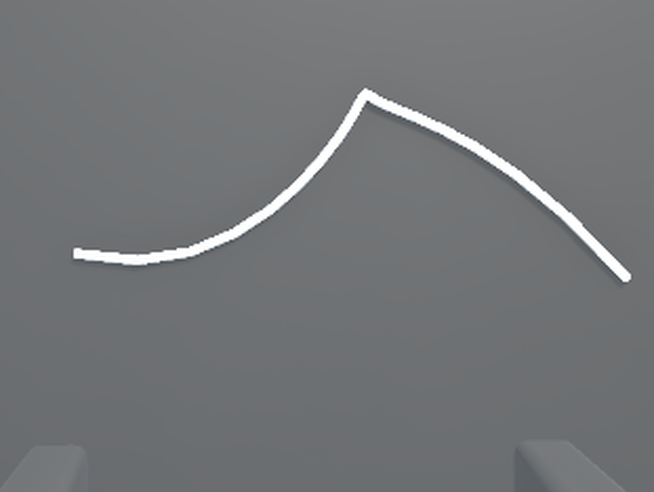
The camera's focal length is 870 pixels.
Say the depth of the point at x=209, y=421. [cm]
In camera coordinates, the point at x=209, y=421 has a depth of 44.5 cm.
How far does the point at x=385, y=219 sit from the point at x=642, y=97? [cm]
The segment joining the point at x=642, y=97 and the point at x=385, y=219 has a length of 13.7 cm.
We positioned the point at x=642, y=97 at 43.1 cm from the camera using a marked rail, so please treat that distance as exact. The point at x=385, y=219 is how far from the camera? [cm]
In camera coordinates, the point at x=385, y=219 has a depth of 43.3 cm.
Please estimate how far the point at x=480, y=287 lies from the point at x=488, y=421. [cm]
Taking depth into account, the point at x=480, y=287 and the point at x=488, y=421 are 6.9 cm apart.
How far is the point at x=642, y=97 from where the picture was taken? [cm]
In camera coordinates, the point at x=642, y=97 has a depth of 43.1 cm.
